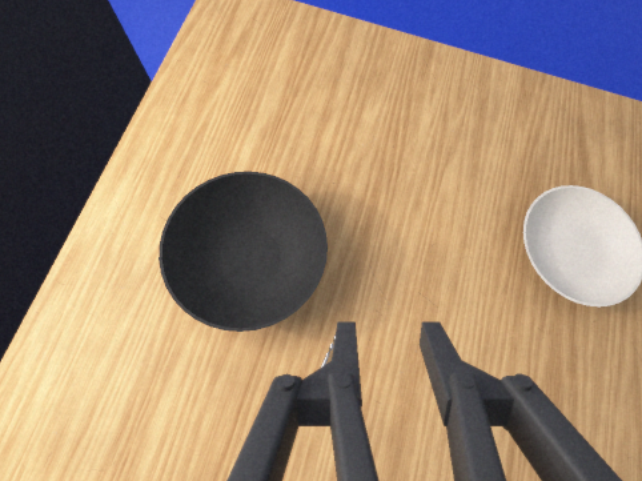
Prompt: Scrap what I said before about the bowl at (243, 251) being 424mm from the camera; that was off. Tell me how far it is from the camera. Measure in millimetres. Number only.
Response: 408

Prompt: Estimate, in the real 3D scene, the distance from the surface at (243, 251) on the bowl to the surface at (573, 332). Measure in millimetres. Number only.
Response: 371

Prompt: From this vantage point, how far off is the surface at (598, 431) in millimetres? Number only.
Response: 380

